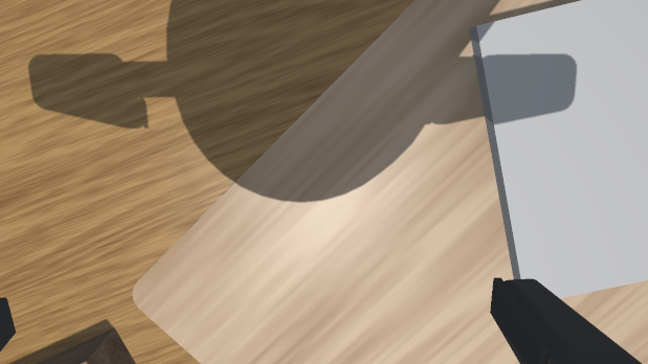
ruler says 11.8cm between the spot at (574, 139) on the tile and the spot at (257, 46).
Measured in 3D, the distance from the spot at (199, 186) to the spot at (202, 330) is 5.9cm.
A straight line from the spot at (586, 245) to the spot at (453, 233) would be 4.8cm long.
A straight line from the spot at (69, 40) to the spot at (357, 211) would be 12.4cm long.
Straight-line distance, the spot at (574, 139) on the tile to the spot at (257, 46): 11.8cm.
